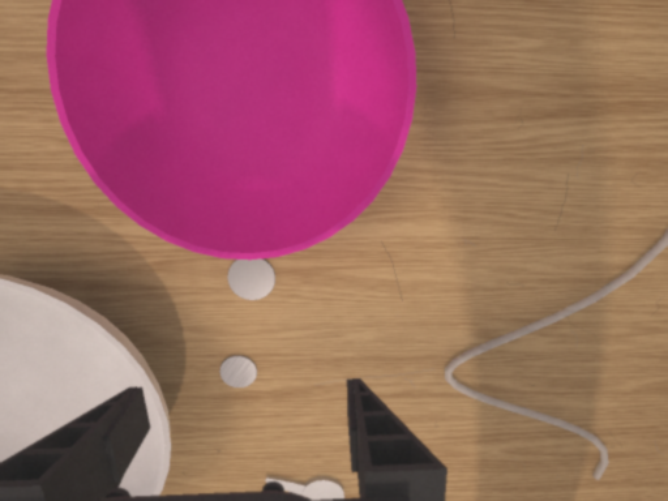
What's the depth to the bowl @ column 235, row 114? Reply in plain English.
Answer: Maybe 7.3 inches.
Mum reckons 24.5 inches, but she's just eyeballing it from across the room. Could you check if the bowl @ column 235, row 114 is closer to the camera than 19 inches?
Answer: yes
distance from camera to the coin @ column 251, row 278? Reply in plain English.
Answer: Approximately 8.4 inches.
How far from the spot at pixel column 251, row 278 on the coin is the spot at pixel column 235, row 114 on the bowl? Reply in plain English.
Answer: Looks like 3.2 inches.
